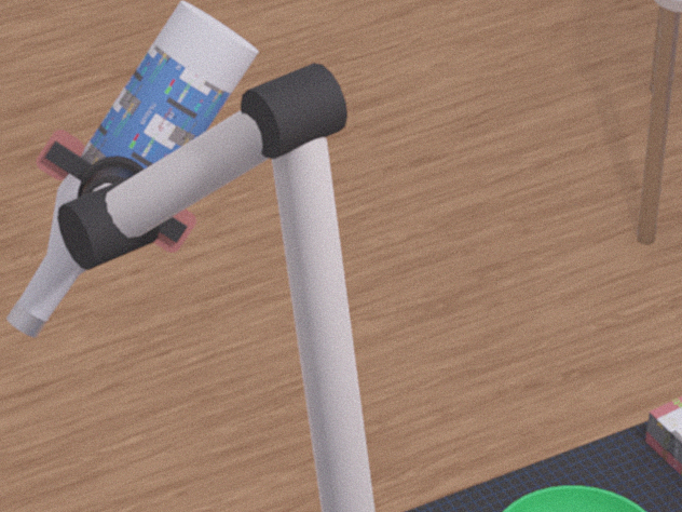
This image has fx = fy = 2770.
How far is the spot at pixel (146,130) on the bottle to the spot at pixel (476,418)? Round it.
It comes to 173 centimetres.
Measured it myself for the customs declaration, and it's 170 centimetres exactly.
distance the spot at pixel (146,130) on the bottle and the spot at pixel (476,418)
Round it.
170 centimetres
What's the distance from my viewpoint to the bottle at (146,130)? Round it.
Depth: 221 centimetres.
